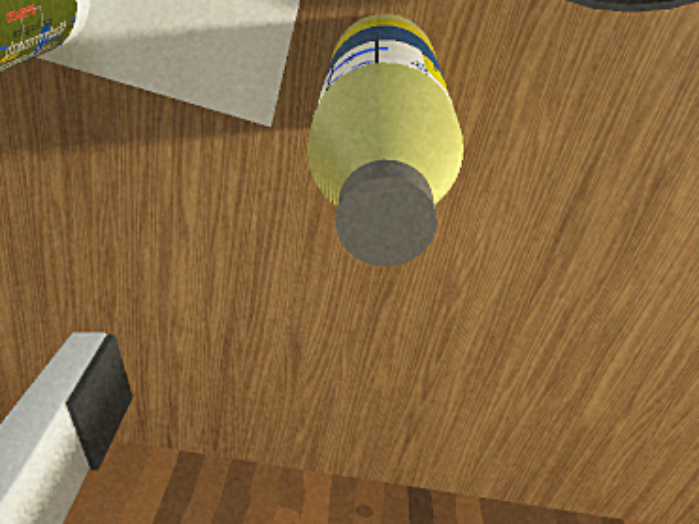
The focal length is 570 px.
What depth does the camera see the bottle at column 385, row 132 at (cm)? 18.4 centimeters
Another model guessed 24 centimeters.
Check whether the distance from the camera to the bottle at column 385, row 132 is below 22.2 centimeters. Yes
